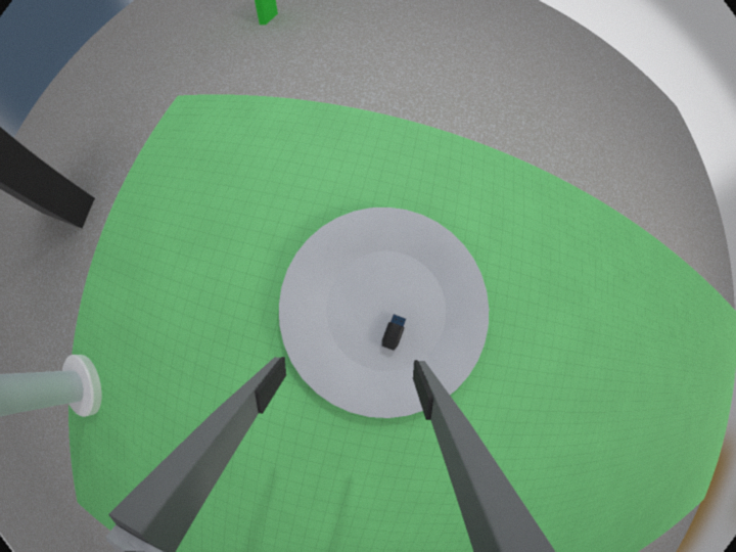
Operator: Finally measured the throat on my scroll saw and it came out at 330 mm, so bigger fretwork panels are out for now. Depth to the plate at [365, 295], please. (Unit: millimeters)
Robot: around 291 mm
